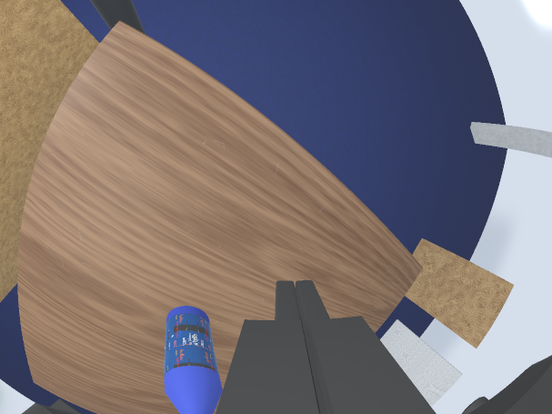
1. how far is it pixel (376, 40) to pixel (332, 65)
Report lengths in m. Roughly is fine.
0.53
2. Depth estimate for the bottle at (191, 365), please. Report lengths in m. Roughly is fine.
0.17
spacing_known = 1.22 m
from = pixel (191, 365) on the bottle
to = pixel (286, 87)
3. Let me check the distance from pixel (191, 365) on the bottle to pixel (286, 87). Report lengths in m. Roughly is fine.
1.22
